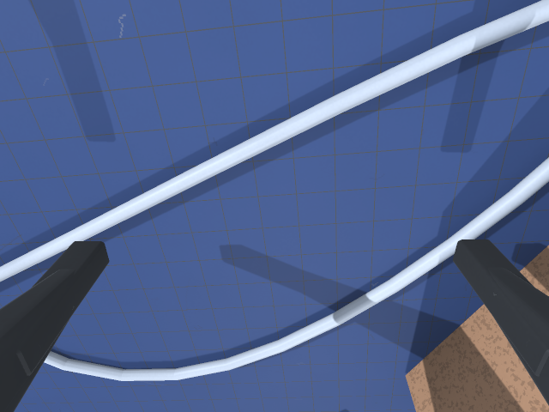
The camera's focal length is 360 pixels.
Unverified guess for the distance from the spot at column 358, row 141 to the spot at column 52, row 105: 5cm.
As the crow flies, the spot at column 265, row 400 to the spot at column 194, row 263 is 9cm.
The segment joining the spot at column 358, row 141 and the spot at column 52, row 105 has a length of 9cm.
